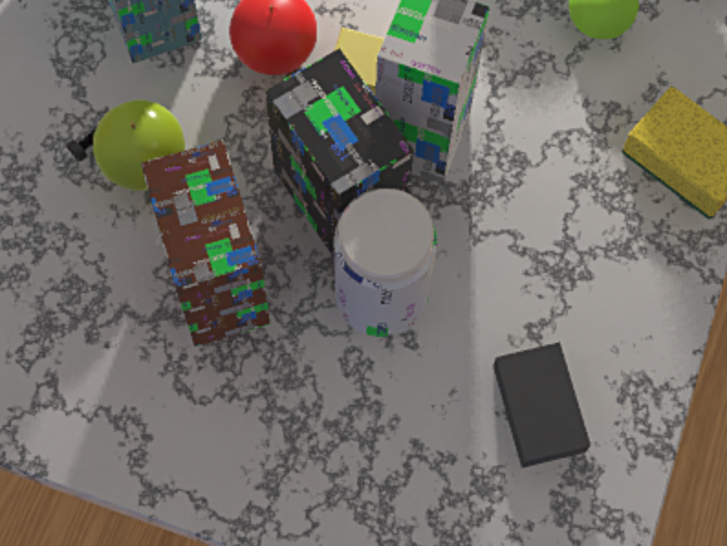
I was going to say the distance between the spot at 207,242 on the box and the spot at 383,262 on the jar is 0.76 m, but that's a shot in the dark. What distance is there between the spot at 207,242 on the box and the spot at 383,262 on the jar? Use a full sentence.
Taking depth into account, the spot at 207,242 on the box and the spot at 383,262 on the jar are 0.129 m apart.

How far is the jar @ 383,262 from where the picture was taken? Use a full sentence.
The jar @ 383,262 has a depth from the camera of 1.1 m.

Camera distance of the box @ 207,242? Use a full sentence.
The camera is separated from the box @ 207,242 by 1.103 m.

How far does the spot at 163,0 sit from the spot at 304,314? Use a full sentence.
Going straight from the spot at 304,314 to the spot at 163,0 covers 0.282 m.

